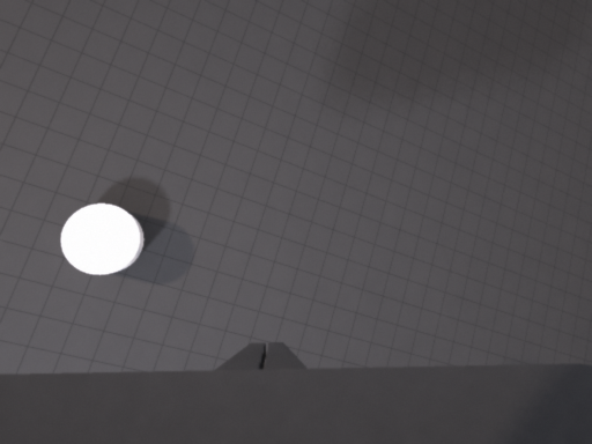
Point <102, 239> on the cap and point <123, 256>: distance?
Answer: 1.6 centimeters.
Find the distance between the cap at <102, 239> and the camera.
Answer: 22.7 centimeters.
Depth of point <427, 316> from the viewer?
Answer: 31.3 centimeters.
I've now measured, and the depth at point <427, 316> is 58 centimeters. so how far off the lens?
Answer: 58 centimeters.
